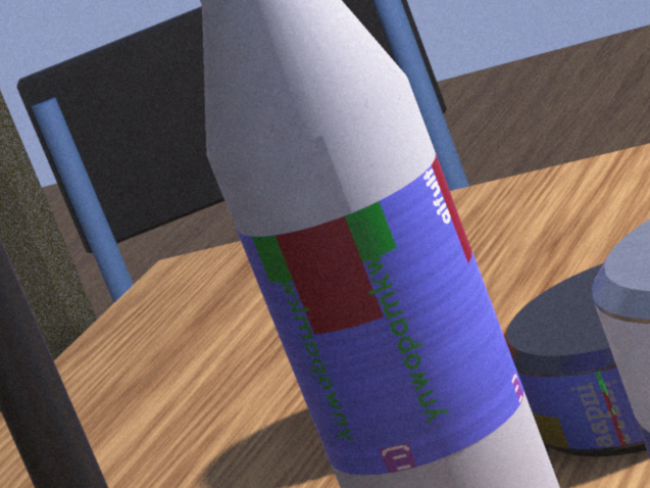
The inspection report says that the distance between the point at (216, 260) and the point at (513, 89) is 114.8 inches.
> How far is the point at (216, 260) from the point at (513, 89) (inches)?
114.8
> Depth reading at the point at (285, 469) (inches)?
20.8
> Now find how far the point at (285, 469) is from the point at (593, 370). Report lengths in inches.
4.1
